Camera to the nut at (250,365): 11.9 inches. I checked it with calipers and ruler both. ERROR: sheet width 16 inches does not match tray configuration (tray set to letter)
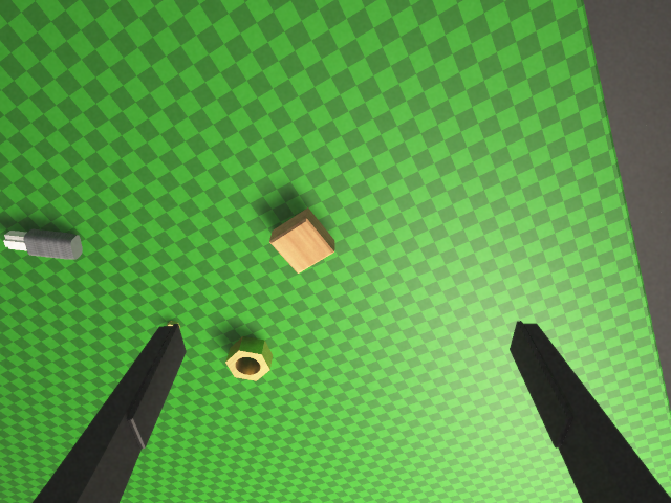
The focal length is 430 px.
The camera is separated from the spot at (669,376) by 40.6 inches.
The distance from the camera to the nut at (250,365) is 11.9 inches.
